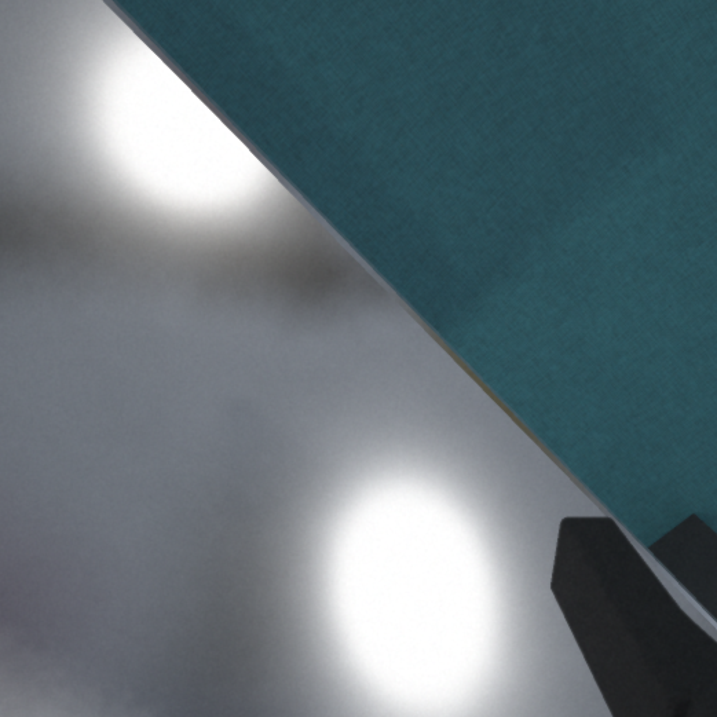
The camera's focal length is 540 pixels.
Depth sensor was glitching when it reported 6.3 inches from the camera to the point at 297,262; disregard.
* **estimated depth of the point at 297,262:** 7.4 inches.
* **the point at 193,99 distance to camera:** 6.7 inches.
